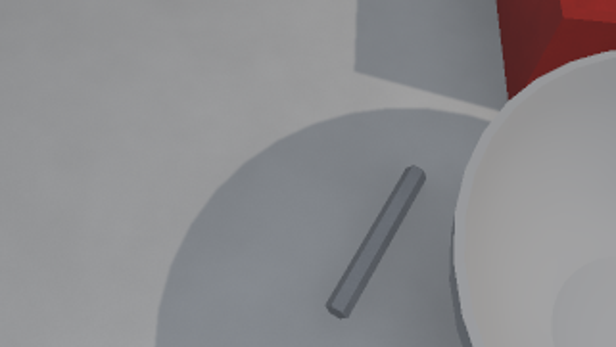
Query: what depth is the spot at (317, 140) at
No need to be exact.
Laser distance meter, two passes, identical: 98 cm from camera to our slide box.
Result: 25 cm
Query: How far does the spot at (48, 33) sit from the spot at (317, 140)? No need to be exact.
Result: 13 cm
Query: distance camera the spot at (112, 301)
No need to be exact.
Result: 21 cm
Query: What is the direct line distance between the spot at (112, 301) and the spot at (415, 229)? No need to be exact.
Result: 12 cm
